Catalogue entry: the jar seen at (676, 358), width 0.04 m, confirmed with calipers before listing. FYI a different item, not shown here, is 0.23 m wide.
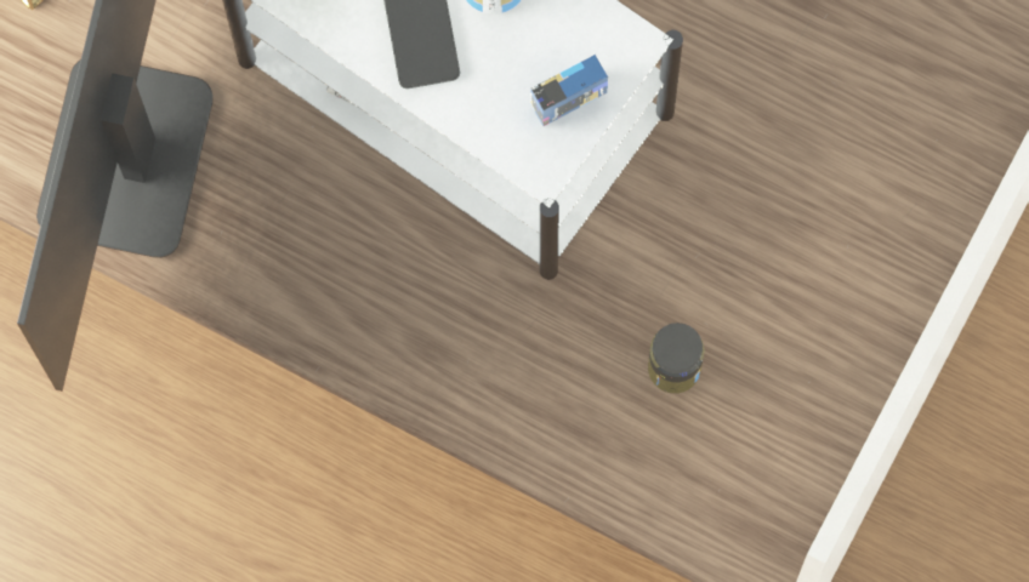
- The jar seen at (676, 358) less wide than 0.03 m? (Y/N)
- N
